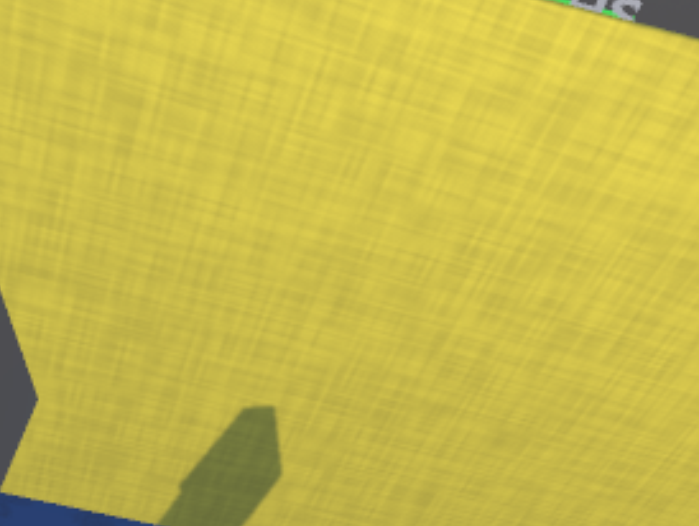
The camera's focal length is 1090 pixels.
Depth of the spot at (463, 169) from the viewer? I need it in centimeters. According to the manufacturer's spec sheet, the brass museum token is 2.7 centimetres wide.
21 cm
